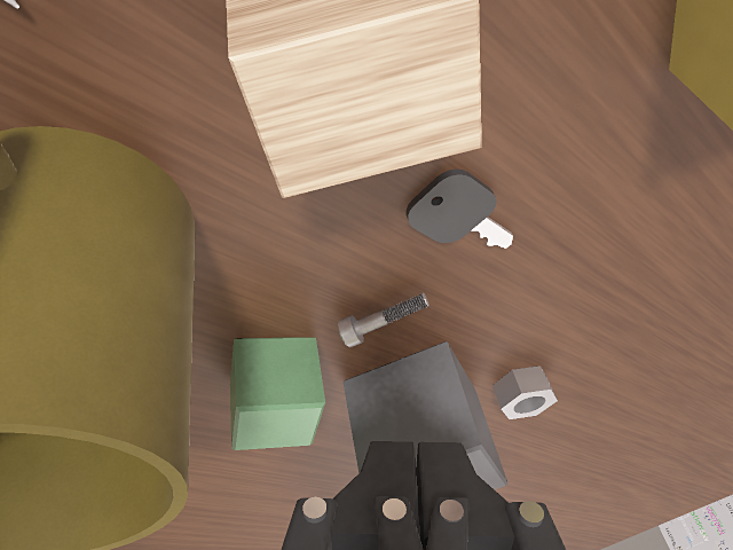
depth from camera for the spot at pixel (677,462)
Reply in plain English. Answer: The range from the camera to the spot at pixel (677,462) is 43 cm.
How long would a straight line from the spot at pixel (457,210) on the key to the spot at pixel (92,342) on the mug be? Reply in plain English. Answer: The direct distance between the spot at pixel (457,210) on the key and the spot at pixel (92,342) on the mug works out to 12 cm.
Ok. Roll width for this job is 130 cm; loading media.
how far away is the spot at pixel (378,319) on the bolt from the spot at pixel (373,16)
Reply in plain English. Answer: In the real scene, the spot at pixel (378,319) on the bolt and the spot at pixel (373,16) are separated by 13 cm, point to point.
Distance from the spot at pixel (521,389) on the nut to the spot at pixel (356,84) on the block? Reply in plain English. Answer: Going straight from the spot at pixel (356,84) on the block to the spot at pixel (521,389) on the nut covers 20 cm.
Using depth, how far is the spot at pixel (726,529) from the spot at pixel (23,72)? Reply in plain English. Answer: The vector from the spot at pixel (726,529) to the spot at pixel (23,72) has a length of 162 cm.
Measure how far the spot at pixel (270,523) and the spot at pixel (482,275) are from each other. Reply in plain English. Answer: The spot at pixel (270,523) and the spot at pixel (482,275) are 25 cm apart.
